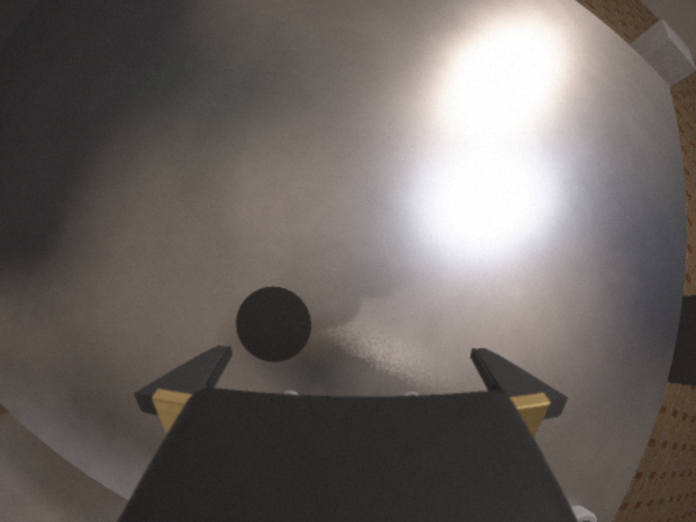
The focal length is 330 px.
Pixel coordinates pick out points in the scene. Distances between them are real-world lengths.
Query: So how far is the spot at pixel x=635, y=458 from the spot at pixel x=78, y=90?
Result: roughly 72.5 centimetres
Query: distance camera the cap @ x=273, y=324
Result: It's roughly 20.1 centimetres from the lens.
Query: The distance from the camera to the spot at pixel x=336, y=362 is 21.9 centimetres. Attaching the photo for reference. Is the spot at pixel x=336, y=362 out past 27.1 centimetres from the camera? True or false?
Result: false
